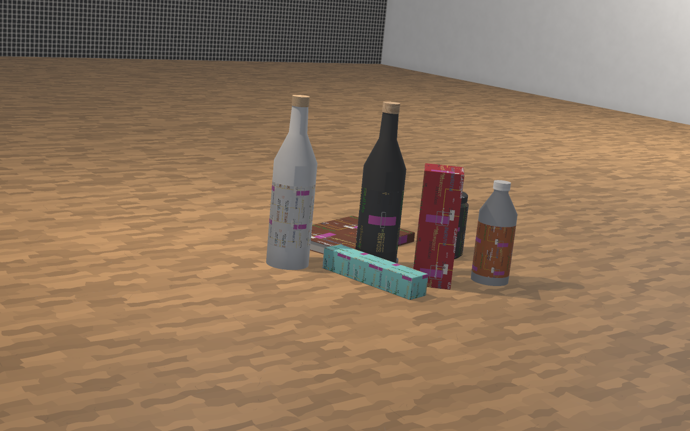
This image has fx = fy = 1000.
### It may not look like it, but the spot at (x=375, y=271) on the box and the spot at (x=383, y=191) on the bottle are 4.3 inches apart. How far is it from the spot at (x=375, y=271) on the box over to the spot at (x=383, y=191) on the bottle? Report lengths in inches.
4.3 inches

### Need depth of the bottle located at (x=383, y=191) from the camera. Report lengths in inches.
About 51.2 inches

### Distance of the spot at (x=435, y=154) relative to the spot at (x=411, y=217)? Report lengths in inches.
About 25.4 inches

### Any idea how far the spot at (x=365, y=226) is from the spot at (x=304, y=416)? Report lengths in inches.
About 18.4 inches

